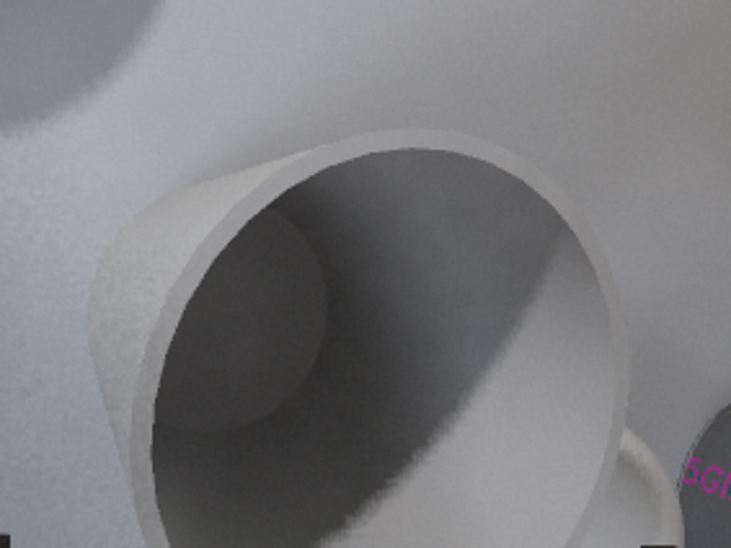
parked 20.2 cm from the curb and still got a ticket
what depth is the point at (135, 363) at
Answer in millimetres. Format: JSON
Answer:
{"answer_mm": 128}
